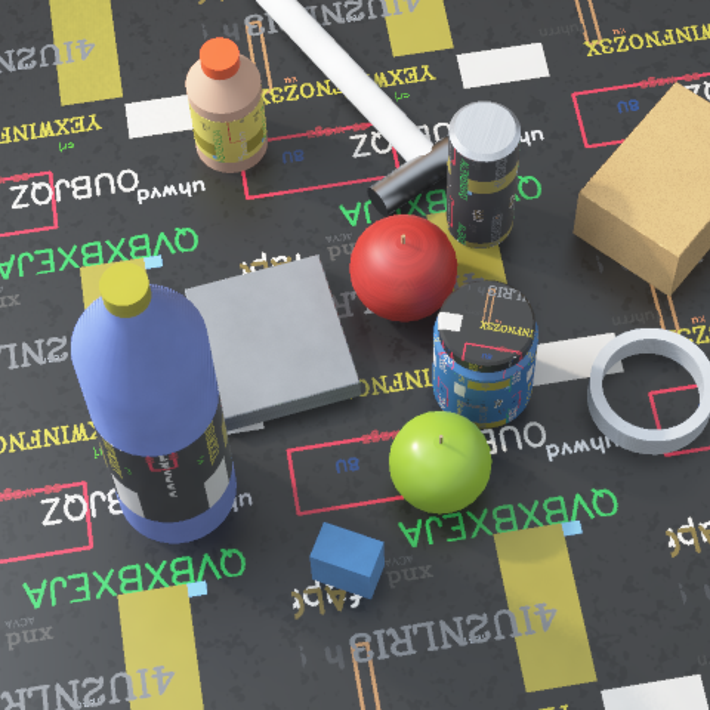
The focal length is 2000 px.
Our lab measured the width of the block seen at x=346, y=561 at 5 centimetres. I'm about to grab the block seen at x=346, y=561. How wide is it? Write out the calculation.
Real size = 5.0 cm, as given
Answer: 5.0 cm
